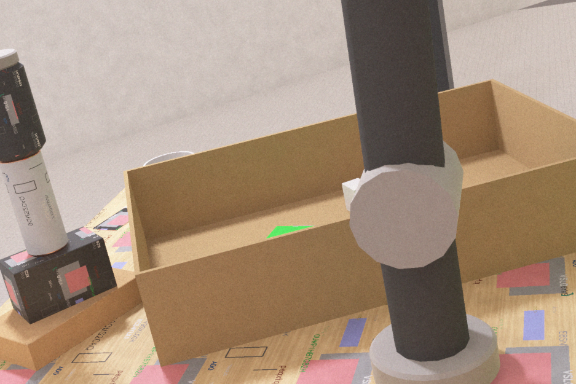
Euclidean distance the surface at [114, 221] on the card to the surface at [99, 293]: 36.3 centimeters
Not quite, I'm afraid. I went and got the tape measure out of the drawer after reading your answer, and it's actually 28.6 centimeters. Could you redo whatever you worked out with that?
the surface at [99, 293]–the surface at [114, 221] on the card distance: 28.6 centimeters
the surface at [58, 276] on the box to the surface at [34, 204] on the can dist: 7.6 centimeters
